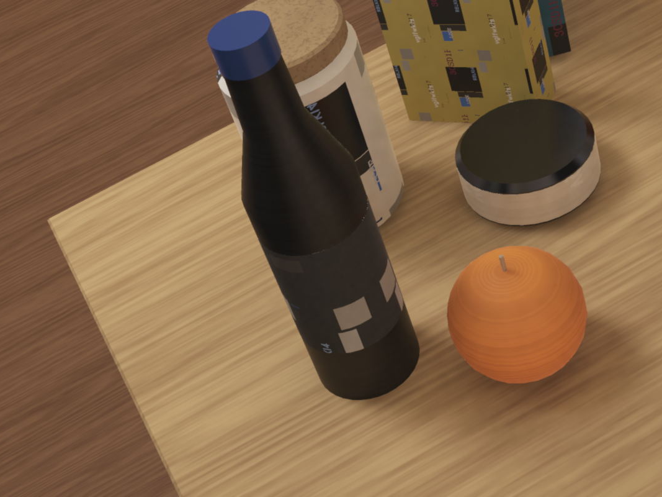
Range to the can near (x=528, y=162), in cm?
77.7 cm

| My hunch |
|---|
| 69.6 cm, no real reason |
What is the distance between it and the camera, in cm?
77.7 cm

